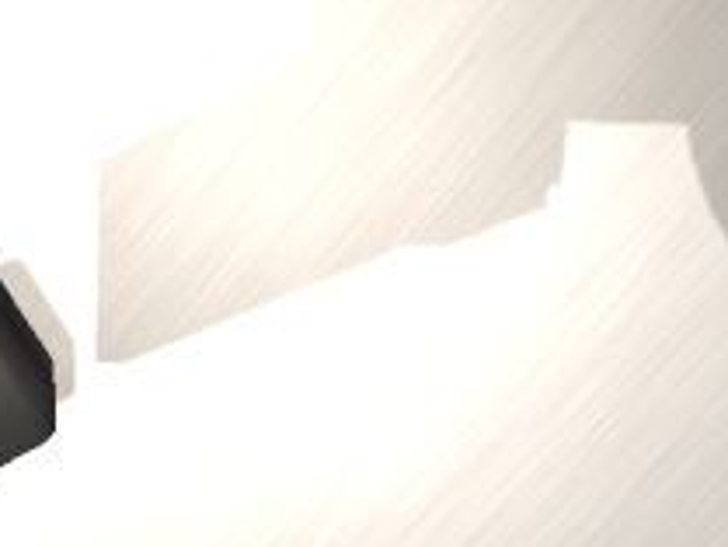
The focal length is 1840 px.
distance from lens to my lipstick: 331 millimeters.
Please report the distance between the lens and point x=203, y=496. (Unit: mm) Maybe 226 millimeters.
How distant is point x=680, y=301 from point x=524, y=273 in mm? Somewhere around 19 millimeters.
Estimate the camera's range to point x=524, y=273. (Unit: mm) Maybe 220 millimeters.
